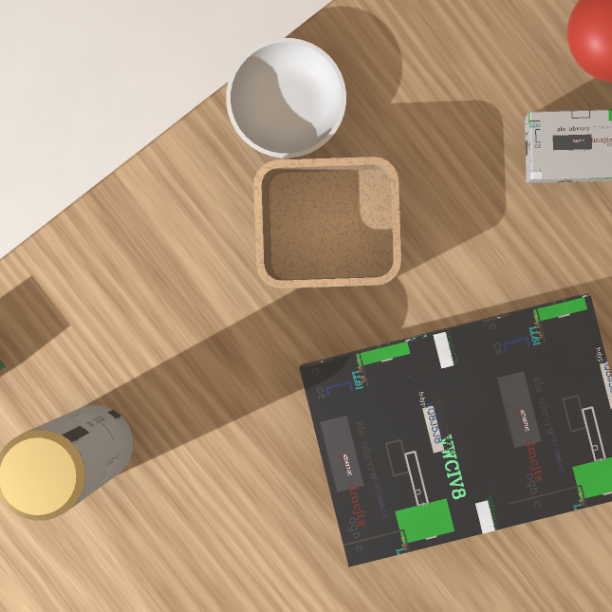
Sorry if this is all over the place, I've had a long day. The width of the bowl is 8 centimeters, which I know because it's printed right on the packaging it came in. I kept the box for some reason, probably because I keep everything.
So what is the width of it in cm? 8 centimeters
